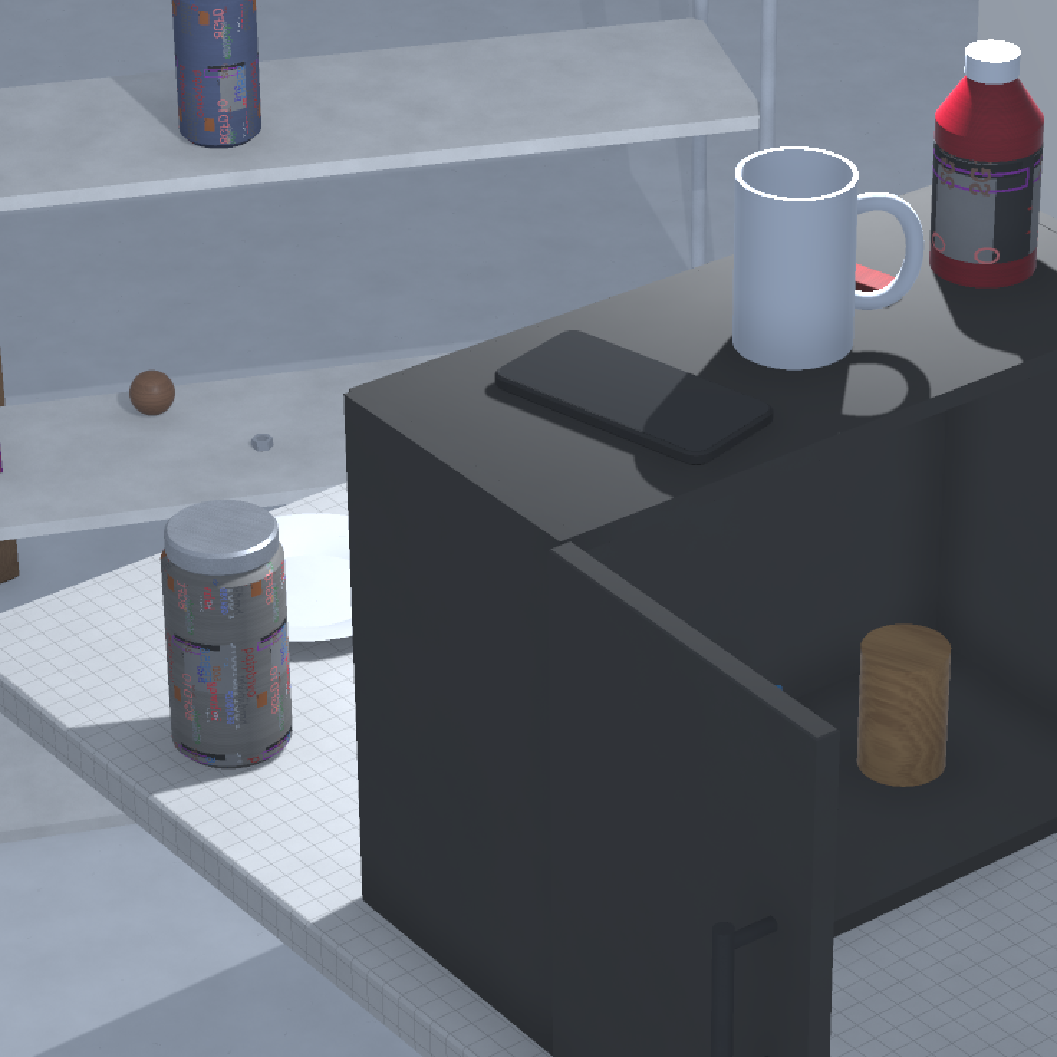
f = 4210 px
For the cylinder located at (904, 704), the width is 0.05 metres.
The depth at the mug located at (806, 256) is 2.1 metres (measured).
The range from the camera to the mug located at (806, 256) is 2.1 metres.
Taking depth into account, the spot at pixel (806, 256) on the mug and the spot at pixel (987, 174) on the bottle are 0.13 metres apart.
